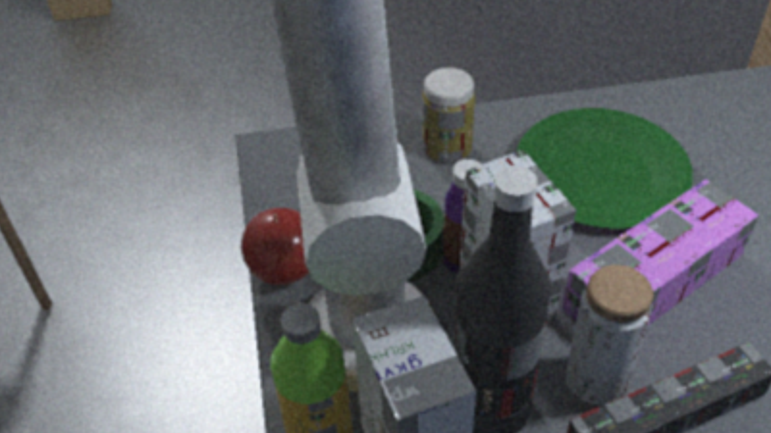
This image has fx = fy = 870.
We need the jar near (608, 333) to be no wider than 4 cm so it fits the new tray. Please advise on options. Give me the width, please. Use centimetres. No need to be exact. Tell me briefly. It measures about 6 cm.
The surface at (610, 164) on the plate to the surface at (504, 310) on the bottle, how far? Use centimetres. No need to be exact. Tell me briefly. Close to 45 cm.
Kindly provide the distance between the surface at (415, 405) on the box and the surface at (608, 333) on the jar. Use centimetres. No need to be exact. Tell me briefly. Somewhere around 20 cm.
